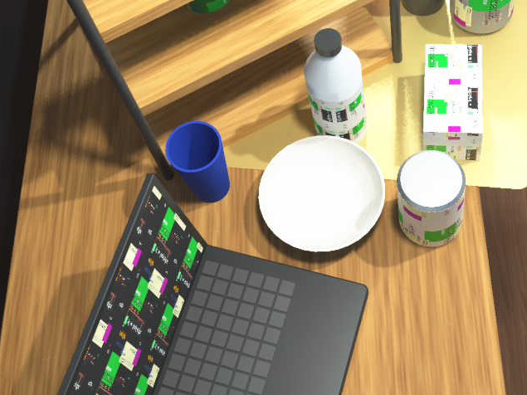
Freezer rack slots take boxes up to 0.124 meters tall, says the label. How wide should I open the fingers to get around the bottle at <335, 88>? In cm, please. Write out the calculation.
Distance ≈ 106.8 cm
Edges: (308, 90), (362, 83)
Apparent size = √((362 - 308)² + (90 - 83)²) = 54 px
Focal length ≈ 940 px
Actual size = distance × apparent size / focal length = 106.8 × 54 / 940 = 6.1 cm
